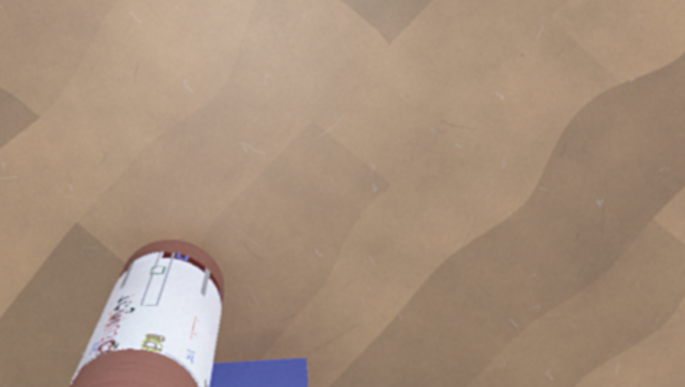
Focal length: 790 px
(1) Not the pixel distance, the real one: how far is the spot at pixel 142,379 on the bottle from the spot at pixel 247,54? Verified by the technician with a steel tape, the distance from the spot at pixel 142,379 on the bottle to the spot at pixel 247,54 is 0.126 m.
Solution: 0.126 m
